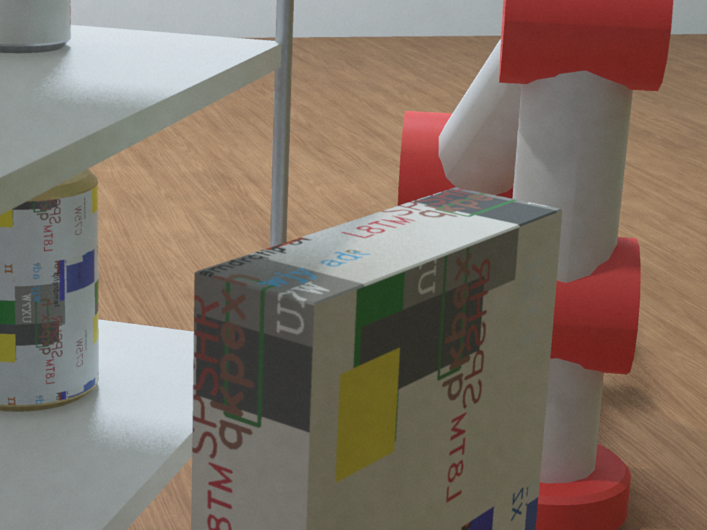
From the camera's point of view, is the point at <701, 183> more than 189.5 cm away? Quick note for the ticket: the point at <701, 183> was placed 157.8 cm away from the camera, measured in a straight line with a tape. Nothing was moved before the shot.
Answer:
no
